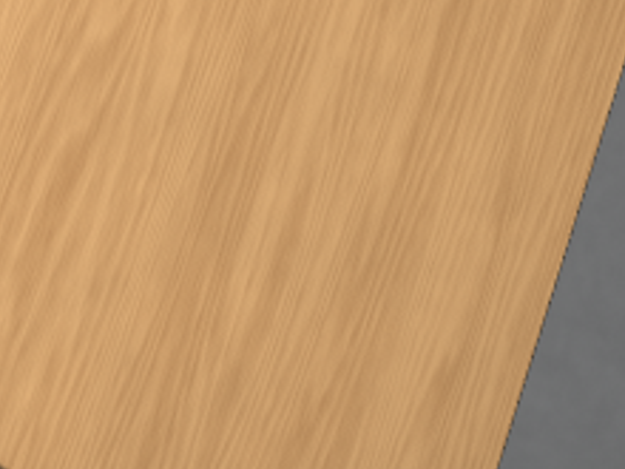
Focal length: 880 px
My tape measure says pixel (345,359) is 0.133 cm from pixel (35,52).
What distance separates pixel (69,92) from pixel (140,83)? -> 0.021 meters
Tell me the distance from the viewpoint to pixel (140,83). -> 0.257 meters
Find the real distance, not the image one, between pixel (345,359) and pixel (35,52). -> 0.133 cm can't be right. It looks like about 0.133 meters.
